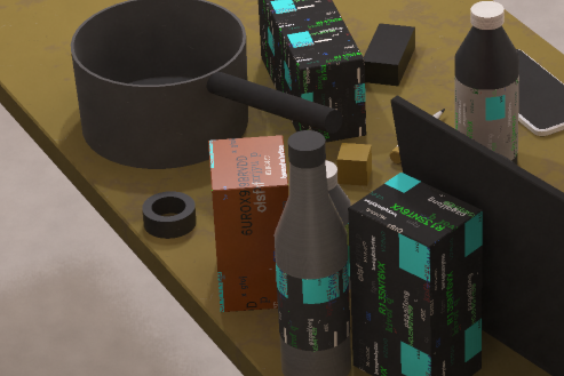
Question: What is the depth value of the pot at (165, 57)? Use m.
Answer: 2.4

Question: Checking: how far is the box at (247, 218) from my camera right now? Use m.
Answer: 2.1

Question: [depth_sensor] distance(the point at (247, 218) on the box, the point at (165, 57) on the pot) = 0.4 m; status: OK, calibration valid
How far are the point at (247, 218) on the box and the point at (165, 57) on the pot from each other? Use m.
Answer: 0.4

